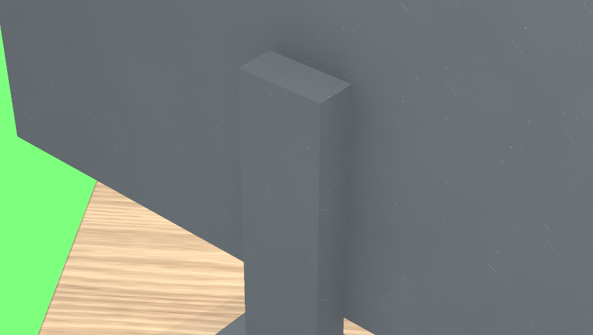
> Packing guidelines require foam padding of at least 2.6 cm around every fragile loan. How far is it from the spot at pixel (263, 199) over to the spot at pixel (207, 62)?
About 8.7 cm
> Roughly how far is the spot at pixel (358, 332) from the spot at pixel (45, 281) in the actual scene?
About 109.4 cm
